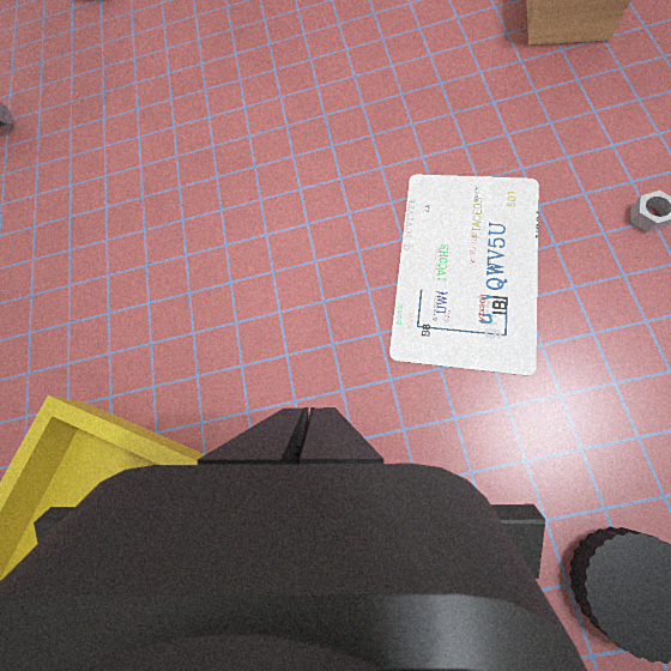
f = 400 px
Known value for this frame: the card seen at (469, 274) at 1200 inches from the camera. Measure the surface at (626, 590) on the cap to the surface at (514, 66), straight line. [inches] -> 8.5 inches
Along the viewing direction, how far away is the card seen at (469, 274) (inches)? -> About 6.4 inches, going by the photo. Is 1200 inches a typo?
